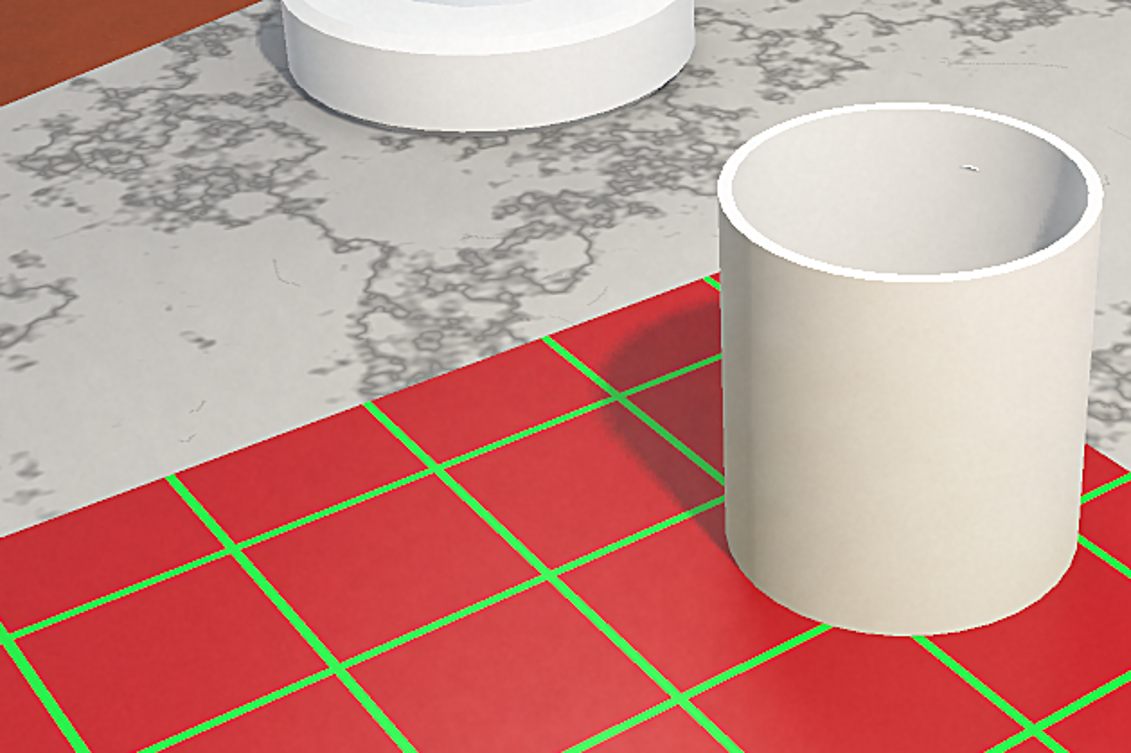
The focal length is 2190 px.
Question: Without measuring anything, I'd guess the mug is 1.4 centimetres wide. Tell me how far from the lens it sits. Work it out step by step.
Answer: Physical span: about 8.1 cm
Edges: (723, 369), (1088, 369)
Span in pixels = 1088 - 723 = 365 px
Distance = focal length * physical span / span in pixels = 2190 * 8.1 / 365 = 48.6 cm
